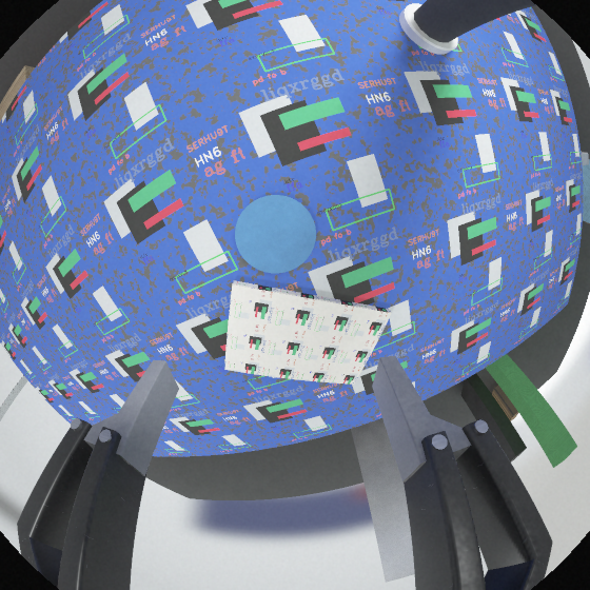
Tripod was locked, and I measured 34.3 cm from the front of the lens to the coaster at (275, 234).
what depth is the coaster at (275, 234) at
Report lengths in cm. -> 34.3 cm
